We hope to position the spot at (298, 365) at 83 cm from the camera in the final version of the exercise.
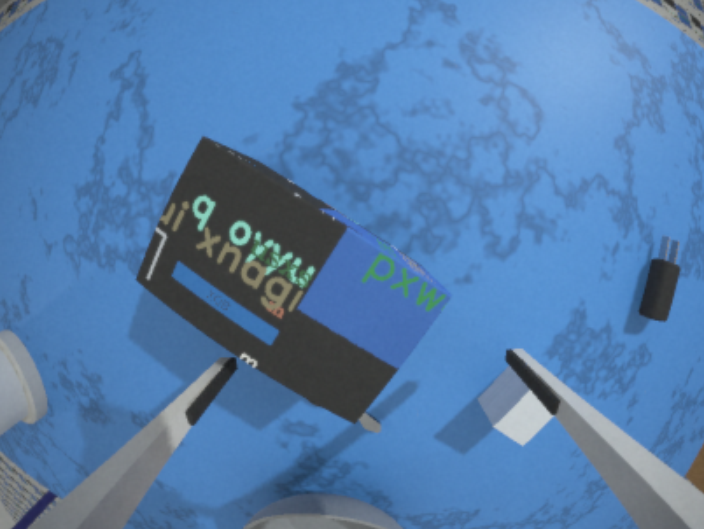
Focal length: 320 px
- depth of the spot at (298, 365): 9.9 cm
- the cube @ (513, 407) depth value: 13.3 cm
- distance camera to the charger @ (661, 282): 13.2 cm
